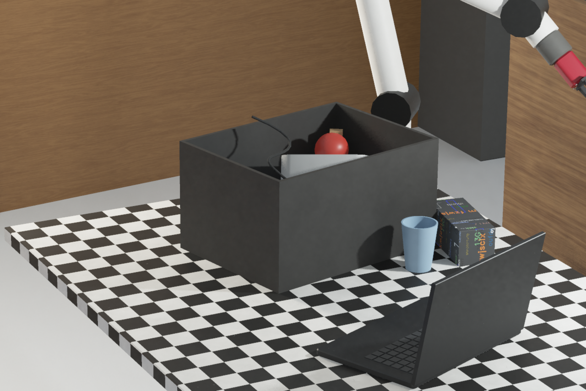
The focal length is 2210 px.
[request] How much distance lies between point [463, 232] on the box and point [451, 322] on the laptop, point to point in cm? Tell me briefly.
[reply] approx 52 cm
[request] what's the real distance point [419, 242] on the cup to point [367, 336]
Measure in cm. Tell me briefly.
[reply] roughly 34 cm
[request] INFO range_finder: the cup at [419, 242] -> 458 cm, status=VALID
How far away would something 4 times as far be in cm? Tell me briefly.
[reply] Going by the figure you gave, it's 1832 cm.
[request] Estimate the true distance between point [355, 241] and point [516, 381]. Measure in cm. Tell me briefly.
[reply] Straight line: 62 cm.
